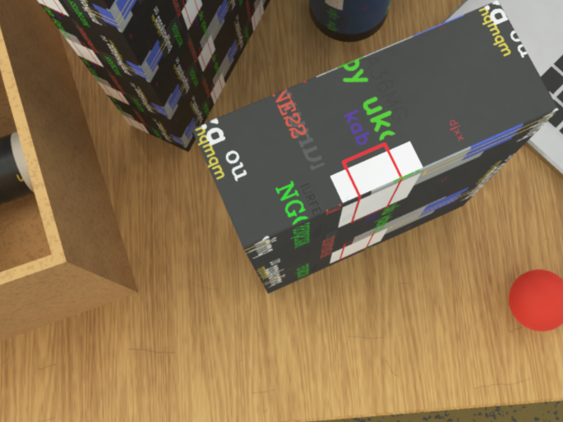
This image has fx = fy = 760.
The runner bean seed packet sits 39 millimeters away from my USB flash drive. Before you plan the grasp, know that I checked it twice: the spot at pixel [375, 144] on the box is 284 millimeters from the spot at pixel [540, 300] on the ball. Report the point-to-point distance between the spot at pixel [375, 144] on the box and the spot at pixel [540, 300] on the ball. 284 millimeters, going by the figure you gave.
